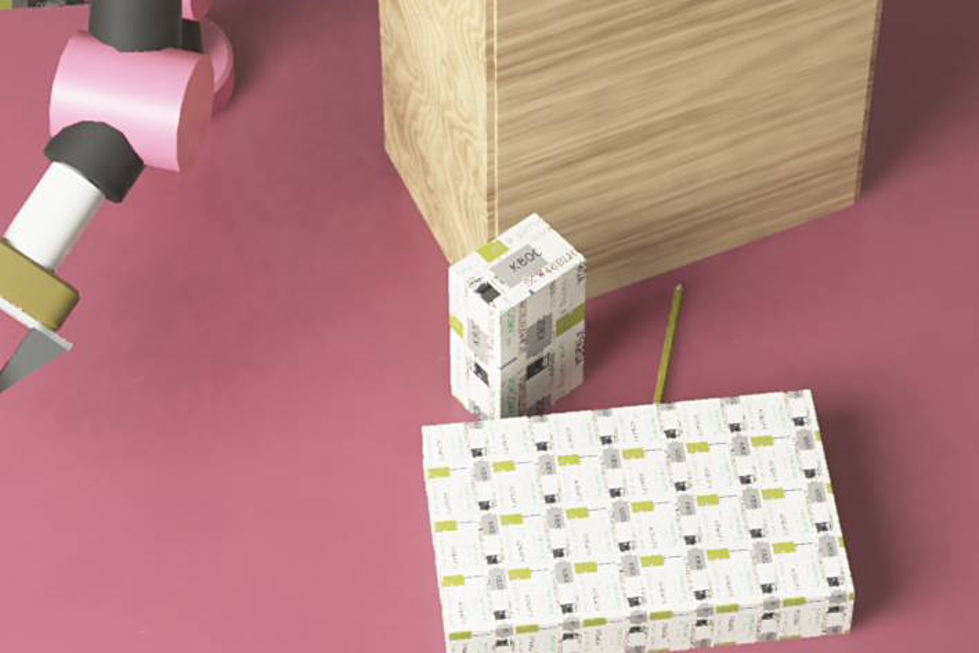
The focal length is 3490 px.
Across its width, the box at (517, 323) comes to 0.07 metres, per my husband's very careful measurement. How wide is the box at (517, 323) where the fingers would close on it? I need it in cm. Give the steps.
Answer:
Real size = 7.0 cm (from the question)
There's nothing to calculate: the width is 7.0 cm.
